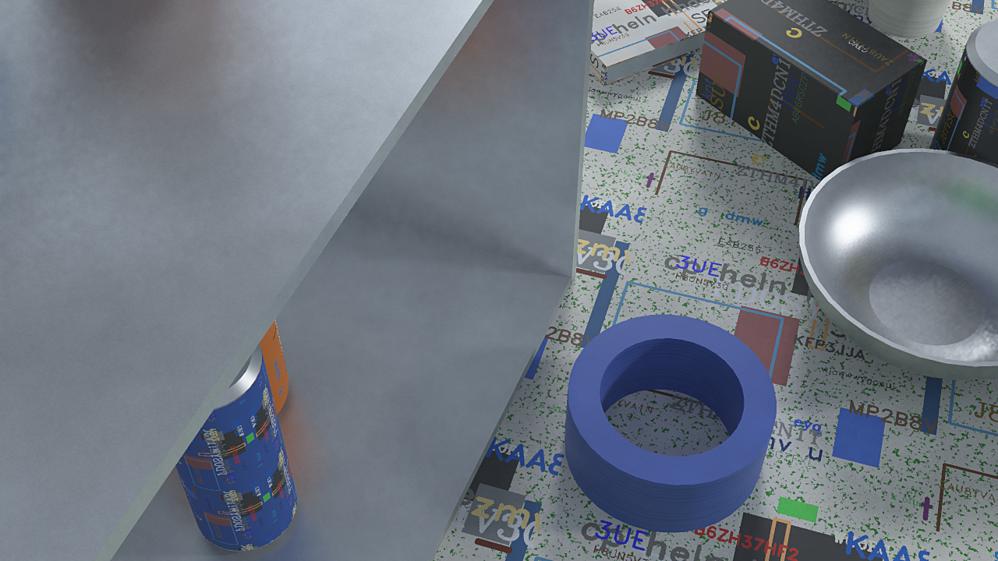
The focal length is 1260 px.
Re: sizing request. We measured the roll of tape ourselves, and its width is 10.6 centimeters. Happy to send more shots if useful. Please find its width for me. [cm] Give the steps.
Actual span ≈ 10.6 cm, as given
Answer: 10.6 cm
